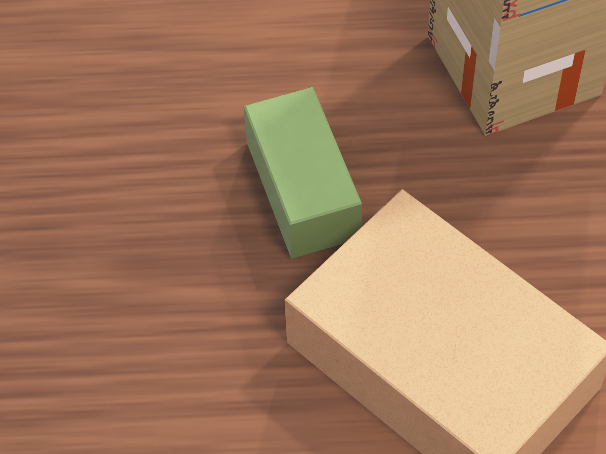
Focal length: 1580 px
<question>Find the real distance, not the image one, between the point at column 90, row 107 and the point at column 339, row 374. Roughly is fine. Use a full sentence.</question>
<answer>Between the point at column 90, row 107 and the point at column 339, row 374, the distance is 0.2 m.</answer>
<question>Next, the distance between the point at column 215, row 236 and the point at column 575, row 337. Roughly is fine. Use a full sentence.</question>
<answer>The direct distance between the point at column 215, row 236 and the point at column 575, row 337 works out to 0.19 m.</answer>
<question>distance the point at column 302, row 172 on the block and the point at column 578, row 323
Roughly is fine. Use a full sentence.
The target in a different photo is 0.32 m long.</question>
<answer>The vector from the point at column 302, row 172 on the block to the point at column 578, row 323 has a length of 0.15 m.</answer>
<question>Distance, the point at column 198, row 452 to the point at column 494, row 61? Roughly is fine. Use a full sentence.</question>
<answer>The 3D distance between the point at column 198, row 452 and the point at column 494, row 61 comes to 0.23 m.</answer>
